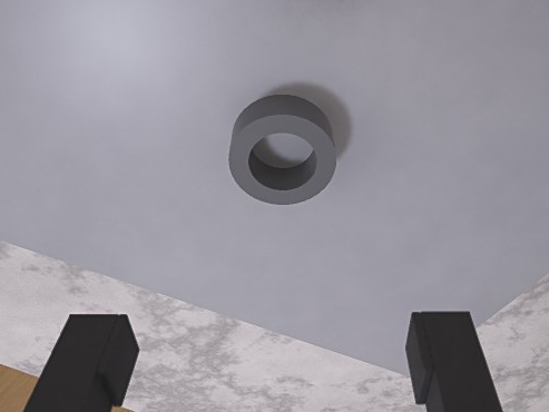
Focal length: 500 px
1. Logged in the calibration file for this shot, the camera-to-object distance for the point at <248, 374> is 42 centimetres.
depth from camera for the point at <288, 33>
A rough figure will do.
Approx. 24 centimetres.
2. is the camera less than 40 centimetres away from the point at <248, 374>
No.
